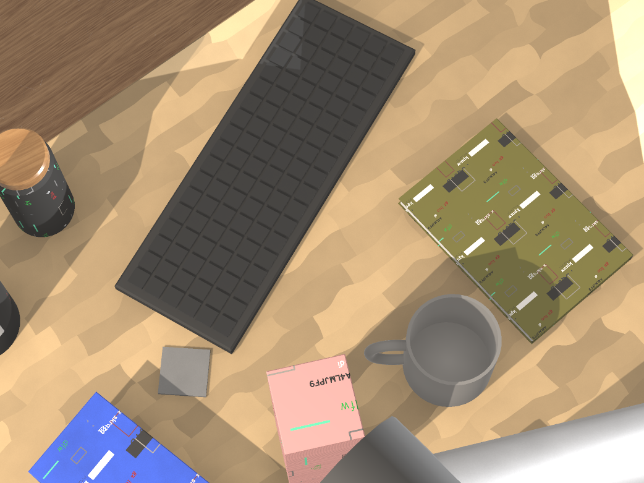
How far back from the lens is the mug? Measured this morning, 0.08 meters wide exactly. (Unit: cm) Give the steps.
Actual size: about 8.0 cm (from the question)
Endpoints: (410, 321), (489, 377)
Size in the image = sqrt((489 - 410)^2 + (377 - 321)^2) = 97 px
Focal length: about 1460 px
Distance = focal length * actual size / size in the image = 1460 * 8.0 / 97 = 120.4 cm
